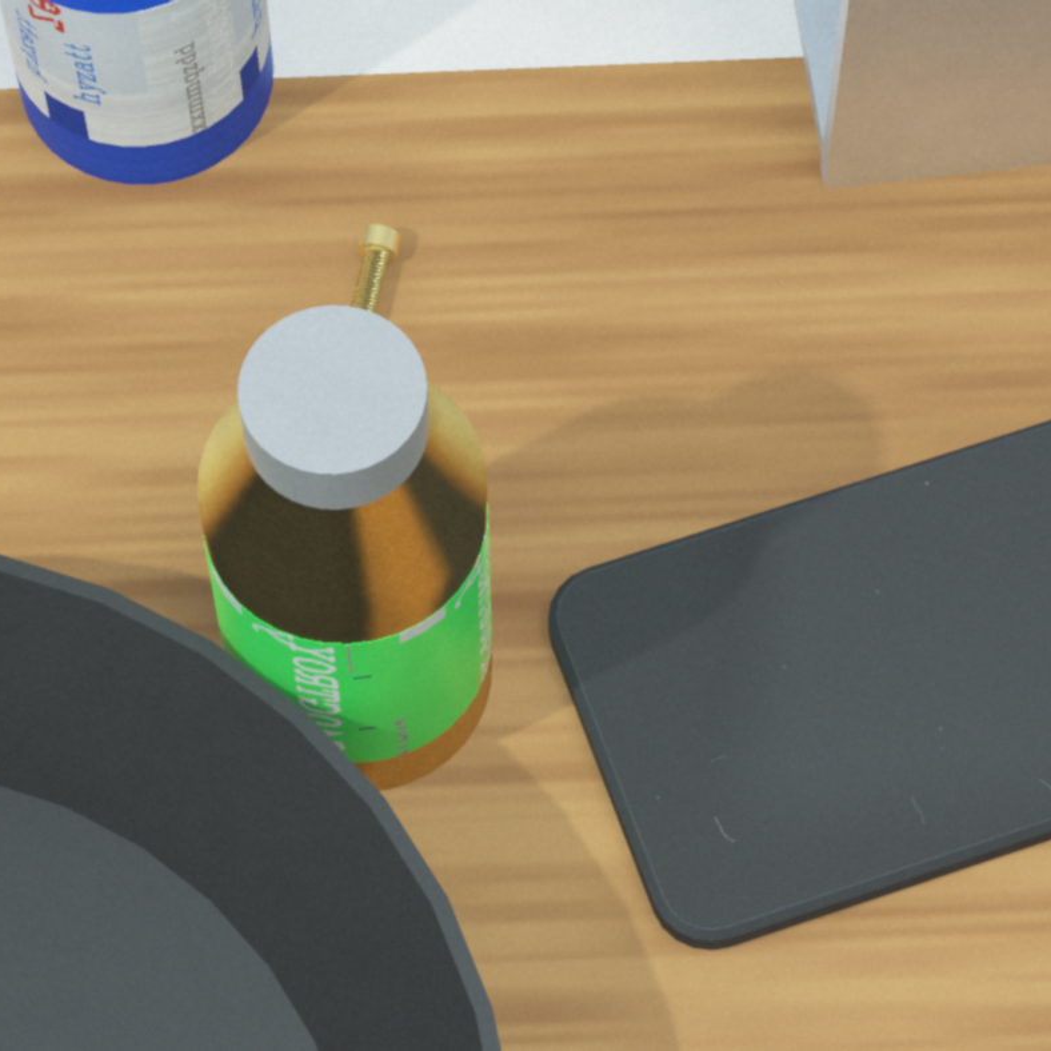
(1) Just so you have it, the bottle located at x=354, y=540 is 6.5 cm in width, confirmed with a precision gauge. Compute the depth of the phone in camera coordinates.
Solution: Approx. 102.3 cm
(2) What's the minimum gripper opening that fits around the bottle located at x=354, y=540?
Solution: 6.5 cm
